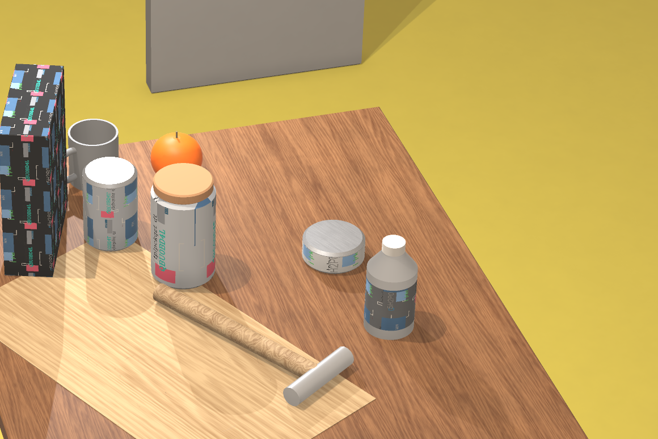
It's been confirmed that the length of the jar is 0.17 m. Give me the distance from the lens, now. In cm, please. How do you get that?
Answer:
Physical span = 17.0 cm (from the question)
Opposite edges: (183, 163), (183, 289)
Apparent span = 289 - 163 = 126 px
Focal length ≈ 2450 px
Distance = focal length × physical span / apparent span = 2450 × 17.0 / 126 = 330.6 cm
